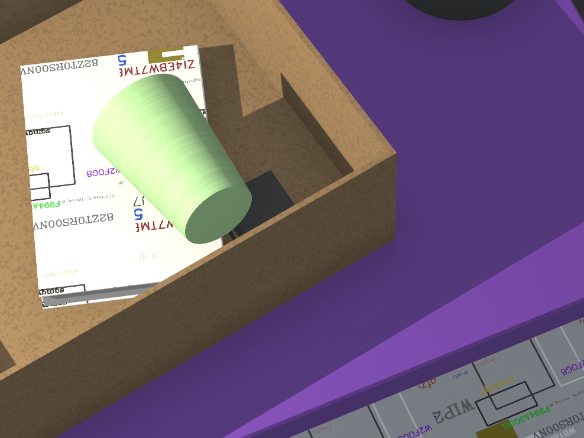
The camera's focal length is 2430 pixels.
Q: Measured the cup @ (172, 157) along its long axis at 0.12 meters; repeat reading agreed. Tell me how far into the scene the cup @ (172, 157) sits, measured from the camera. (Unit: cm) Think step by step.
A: True size = 12.0 cm (from the question)
Endpoints: (118, 93), (243, 218)
Size in pixels = √((243 − 118)² + (218 − 93)²) = 177 px
Depth = focal length × true size ÷ size in pixels = 2430 × 12.0 ÷ 177 = 164.7 cm
